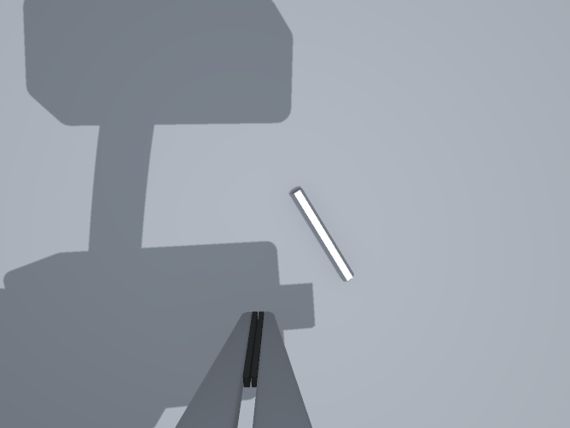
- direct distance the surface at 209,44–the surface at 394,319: 12.5cm
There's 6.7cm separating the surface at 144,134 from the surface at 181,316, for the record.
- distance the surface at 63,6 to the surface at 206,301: 11.1cm
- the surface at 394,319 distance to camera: 14.4cm
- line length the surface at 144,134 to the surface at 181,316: 6.7cm
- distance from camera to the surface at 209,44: 12.2cm
